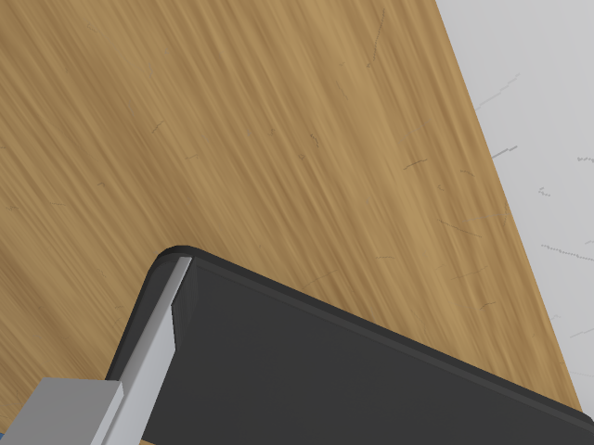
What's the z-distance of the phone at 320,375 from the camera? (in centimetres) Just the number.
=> 16.7
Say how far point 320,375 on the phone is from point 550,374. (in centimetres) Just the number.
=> 7.6
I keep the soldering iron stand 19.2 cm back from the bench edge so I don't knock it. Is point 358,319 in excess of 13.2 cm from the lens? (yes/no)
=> Yes
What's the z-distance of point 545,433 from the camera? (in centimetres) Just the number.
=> 17.2
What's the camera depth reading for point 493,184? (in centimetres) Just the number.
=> 14.6
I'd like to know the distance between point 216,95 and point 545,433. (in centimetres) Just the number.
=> 14.8
